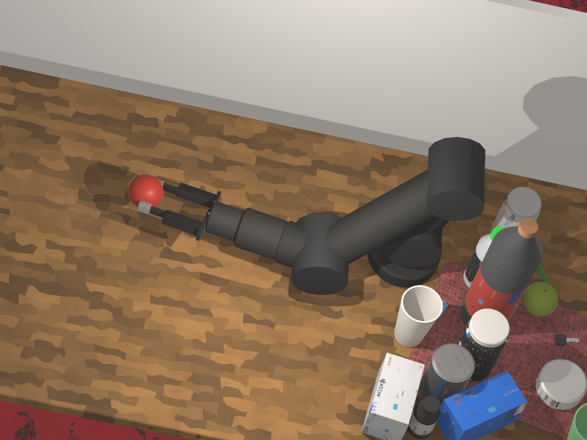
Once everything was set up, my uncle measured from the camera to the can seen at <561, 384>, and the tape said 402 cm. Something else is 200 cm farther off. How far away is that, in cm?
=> 602 cm
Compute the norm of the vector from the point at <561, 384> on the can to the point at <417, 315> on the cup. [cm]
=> 28 cm
